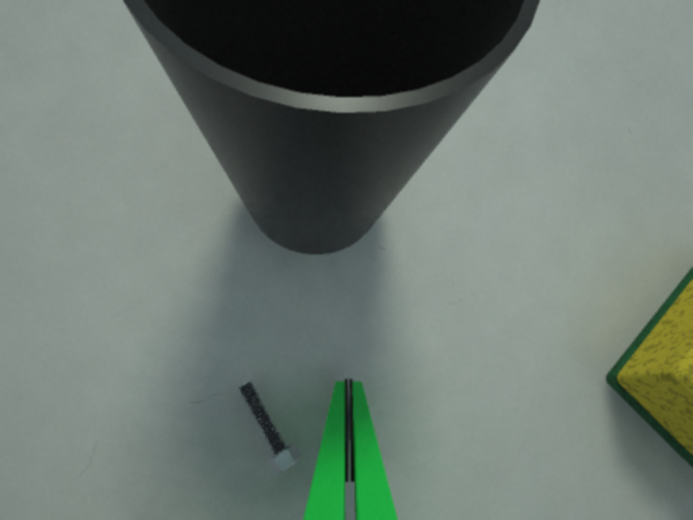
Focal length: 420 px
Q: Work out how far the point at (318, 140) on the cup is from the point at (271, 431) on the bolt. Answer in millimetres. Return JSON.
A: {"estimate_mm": 113}
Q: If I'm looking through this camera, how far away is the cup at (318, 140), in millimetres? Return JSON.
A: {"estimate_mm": 81}
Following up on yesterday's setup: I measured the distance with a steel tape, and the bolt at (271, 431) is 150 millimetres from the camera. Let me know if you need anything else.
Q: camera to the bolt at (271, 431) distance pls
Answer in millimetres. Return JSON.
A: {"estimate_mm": 150}
